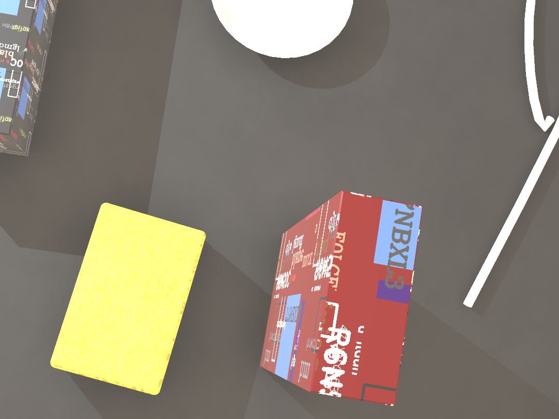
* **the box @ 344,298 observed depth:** 35.2 centimeters
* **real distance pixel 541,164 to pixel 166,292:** 30.1 centimeters
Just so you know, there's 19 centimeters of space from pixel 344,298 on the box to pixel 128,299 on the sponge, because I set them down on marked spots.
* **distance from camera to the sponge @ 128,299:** 49.2 centimeters
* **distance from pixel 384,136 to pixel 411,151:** 2.4 centimeters
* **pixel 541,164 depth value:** 58 centimeters
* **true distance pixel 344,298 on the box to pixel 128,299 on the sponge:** 19 centimeters
